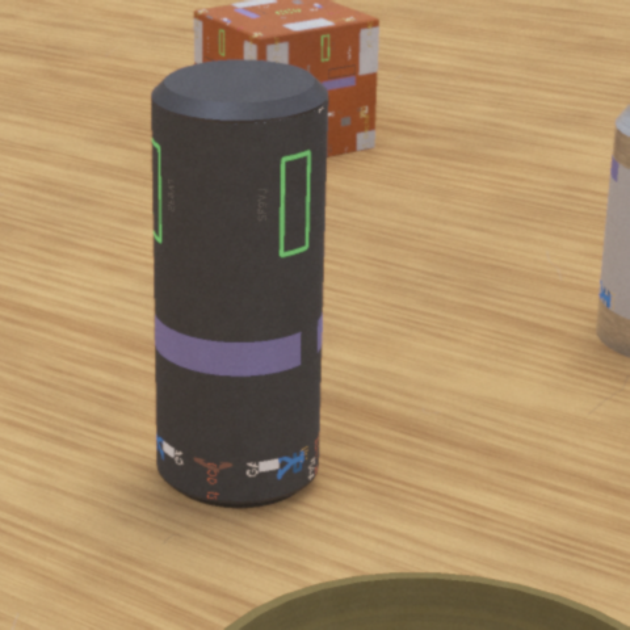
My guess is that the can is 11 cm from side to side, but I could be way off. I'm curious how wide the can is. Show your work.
Distance from the camera ≈ 54.8 cm
Endpoints: (154, 283), (323, 283)
Size in pixels = 323 - 154 = 169 px
Focal length ≈ 1790 px
Real size = distance from the camera × size in pixels / focal length = 54.8 × 169 / 1790 = 5.2 cm
